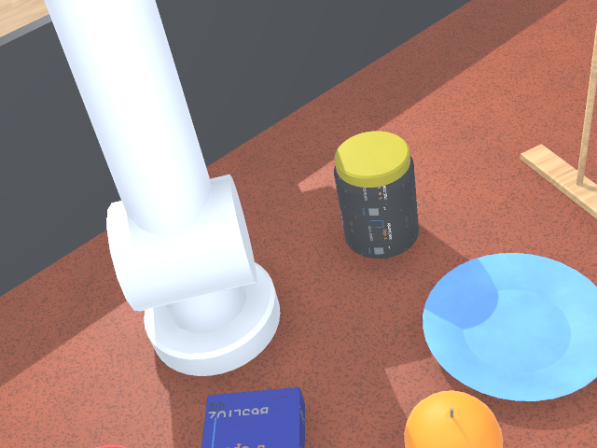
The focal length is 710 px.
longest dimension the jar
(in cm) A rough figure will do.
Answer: 13 centimeters
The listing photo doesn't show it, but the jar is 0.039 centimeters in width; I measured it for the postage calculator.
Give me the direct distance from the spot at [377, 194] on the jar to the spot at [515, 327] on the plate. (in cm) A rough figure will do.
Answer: 18 centimeters
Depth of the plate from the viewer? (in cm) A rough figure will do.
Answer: 66 centimeters
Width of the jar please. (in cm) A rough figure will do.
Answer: It looks closer to 8 centimeters, so I'd double-check that 0.039 centimeters.
